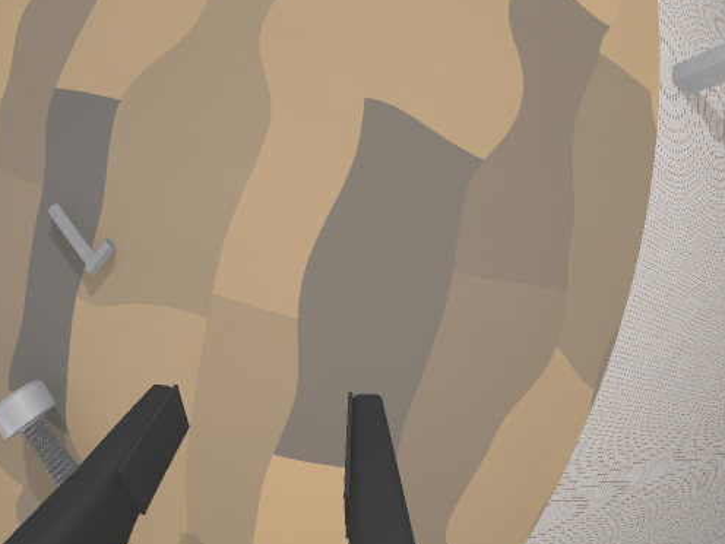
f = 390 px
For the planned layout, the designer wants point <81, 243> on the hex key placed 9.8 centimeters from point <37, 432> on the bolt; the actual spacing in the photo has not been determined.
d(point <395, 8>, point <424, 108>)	4.5 centimeters
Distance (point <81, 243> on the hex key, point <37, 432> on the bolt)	8.1 centimeters
